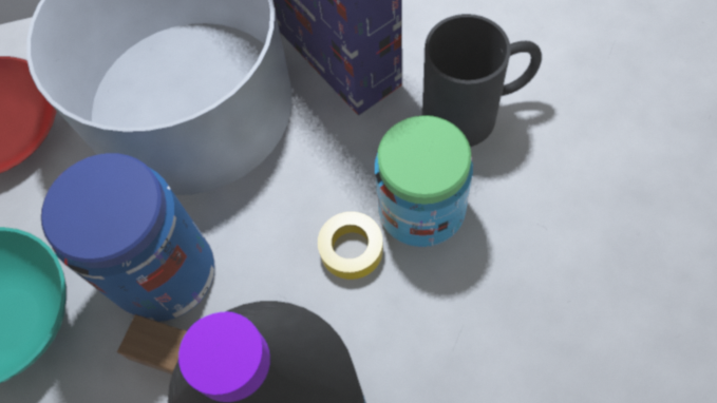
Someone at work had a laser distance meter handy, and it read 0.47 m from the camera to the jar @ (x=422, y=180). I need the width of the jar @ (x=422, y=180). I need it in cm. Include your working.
Depth = 47.0 cm (as stated)
Opposite edges: (376, 181), (470, 181)
Size in pixels = 470 − 376 = 94 px
Focal length ≈ 690 px
Actual size = depth × size in pixels / focal length = 47.0 × 94 / 690 = 6.4 cm
